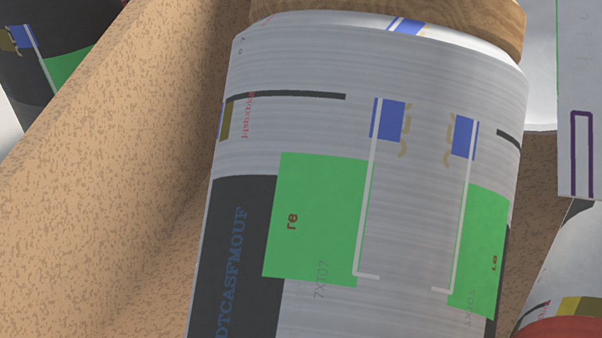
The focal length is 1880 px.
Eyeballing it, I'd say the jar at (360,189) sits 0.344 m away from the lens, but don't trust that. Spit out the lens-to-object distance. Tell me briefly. I'd estimate 0.459 m.
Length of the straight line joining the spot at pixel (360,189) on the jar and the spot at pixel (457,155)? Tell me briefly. roughly 0.027 m
